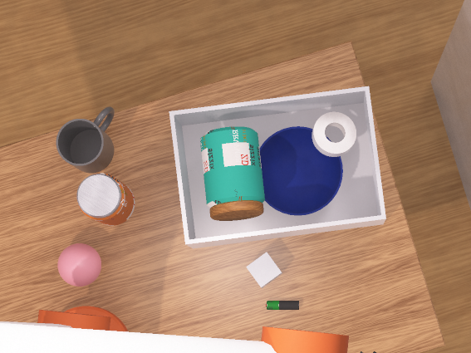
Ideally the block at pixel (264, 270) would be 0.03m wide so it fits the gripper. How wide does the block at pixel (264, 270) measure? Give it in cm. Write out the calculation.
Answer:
Distance from the camera ≈ 220.9 cm
Opposite edges: (254, 277), (274, 262)
Span in pixels = √((274 - 254)² + (277 - 262)²) = 25 px
Focal length ≈ 1440 px
Real span = distance from the camera × span in pixels / focal length = 220.9 × 25 / 1440 = 3.8 cm
